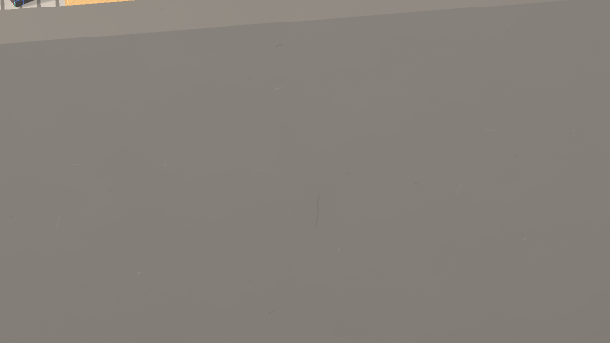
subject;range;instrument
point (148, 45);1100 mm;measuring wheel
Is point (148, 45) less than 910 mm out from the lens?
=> no
